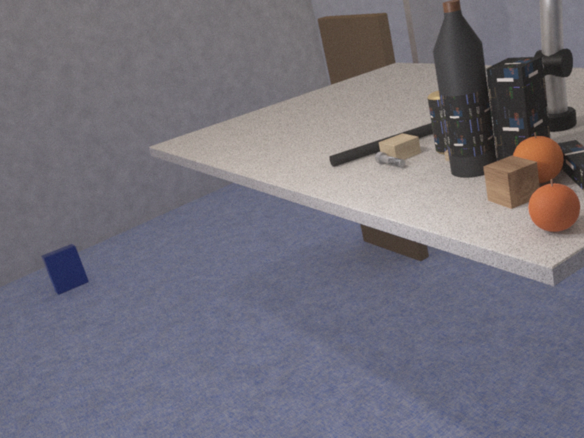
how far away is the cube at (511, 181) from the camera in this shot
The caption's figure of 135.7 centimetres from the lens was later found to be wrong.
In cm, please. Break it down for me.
Actual size ≈ 8.3 cm
Endpoints: (486, 185), (538, 179)
Size in pixels = √((538 - 486)² + (185 - 179)²) = 52 px
Focal length ≈ 700 px
Distance = focal length · actual size / size in pixels = 700 · 8.3 / 52 = 111.7 cm
